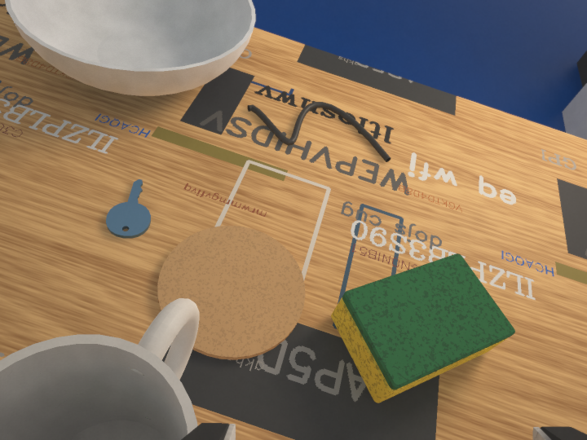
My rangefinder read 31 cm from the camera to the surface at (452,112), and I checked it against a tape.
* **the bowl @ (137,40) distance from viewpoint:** 28 cm
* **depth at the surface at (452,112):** 31 cm
